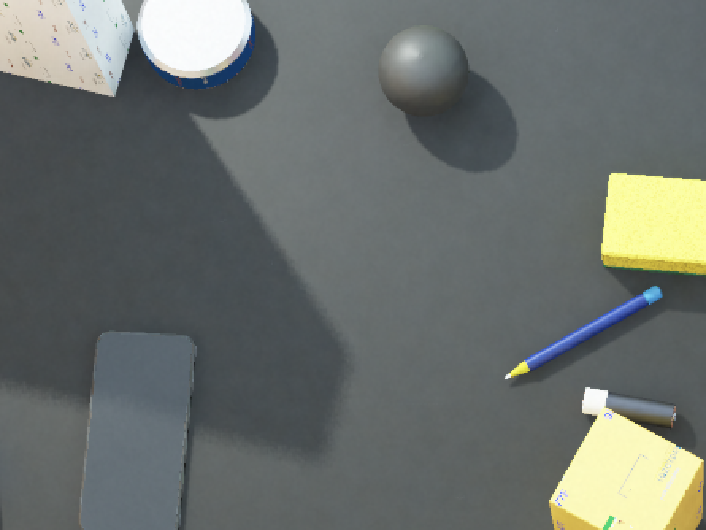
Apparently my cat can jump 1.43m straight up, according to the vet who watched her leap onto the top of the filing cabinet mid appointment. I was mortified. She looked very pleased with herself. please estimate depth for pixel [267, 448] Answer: 2.41m
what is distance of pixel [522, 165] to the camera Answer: 2.45m
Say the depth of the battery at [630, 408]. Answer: 2.37m
